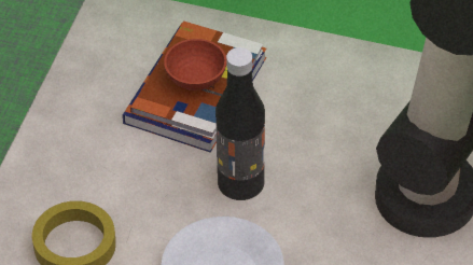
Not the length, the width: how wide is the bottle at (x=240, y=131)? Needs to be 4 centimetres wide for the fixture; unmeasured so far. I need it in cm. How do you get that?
Depth ≈ 207.5 cm
Opposite edges: (216, 123), (264, 123)
Size in the image = 264 - 216 = 48 px
Focal length ≈ 1710 px
Real size = depth × size in the image / focal length = 207.5 × 48 / 1710 = 5.8 cm
